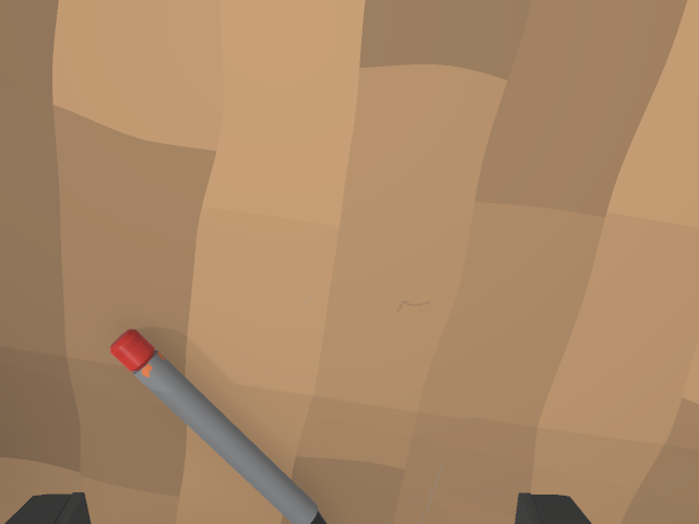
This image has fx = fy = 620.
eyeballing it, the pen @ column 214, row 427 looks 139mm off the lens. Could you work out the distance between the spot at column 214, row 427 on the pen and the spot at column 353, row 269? 55mm
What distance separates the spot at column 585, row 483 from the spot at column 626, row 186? 84mm
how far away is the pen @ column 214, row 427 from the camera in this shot 159mm
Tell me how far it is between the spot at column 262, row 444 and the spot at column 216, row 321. 39mm
